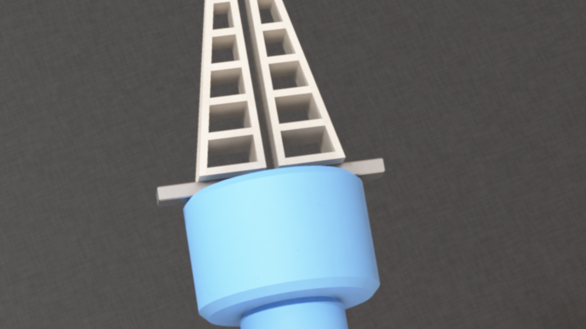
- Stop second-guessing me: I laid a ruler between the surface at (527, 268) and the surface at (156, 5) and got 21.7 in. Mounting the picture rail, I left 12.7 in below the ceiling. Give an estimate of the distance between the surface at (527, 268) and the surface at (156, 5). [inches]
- 21.7 in
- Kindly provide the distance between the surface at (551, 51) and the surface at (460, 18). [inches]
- 4.5 in
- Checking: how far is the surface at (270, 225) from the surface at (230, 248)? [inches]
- 1 in
